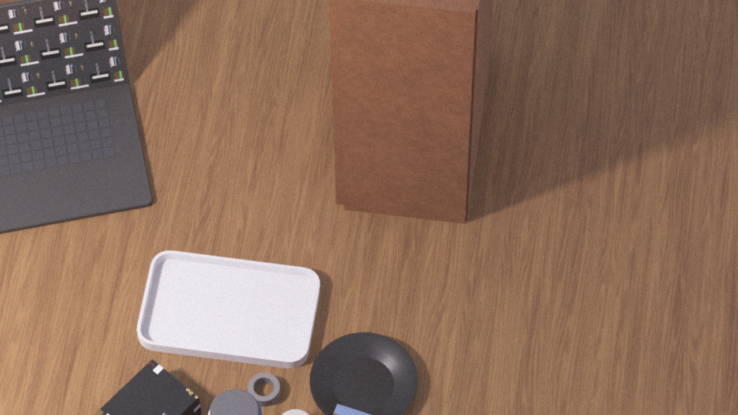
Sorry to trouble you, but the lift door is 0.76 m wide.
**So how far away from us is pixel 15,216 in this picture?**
Approximately 4.14 m

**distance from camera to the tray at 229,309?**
Approximately 4.07 m

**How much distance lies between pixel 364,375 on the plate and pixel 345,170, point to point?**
Approximately 0.32 m

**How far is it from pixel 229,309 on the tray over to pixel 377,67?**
Approximately 0.51 m

